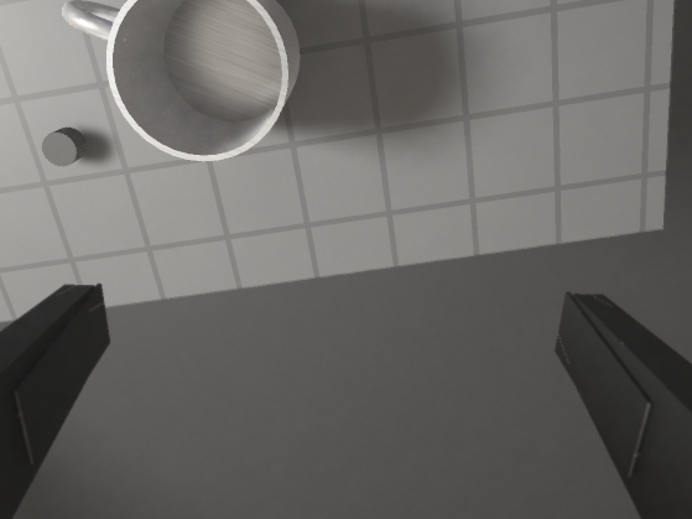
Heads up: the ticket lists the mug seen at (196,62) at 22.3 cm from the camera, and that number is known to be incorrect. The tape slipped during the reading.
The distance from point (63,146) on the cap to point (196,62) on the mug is 9.9 cm.
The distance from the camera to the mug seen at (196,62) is 37.1 cm.
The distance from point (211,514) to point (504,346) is 95.1 cm.
